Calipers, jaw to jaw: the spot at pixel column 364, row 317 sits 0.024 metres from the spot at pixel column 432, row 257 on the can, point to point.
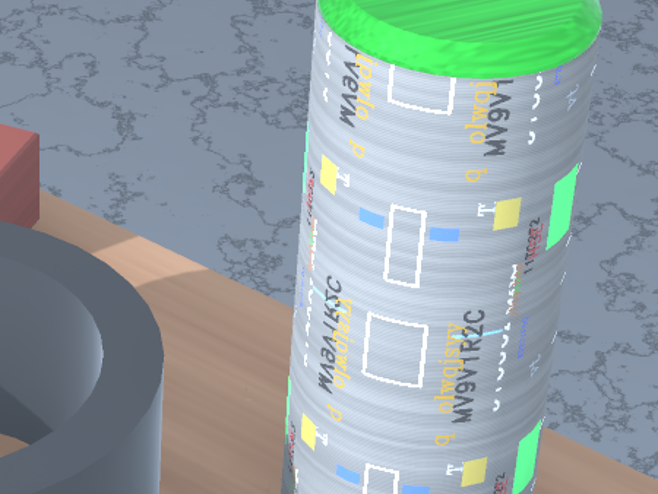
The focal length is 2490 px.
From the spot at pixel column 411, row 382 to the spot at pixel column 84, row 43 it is 2.946 metres.
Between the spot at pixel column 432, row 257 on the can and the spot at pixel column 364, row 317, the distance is 0.024 metres.
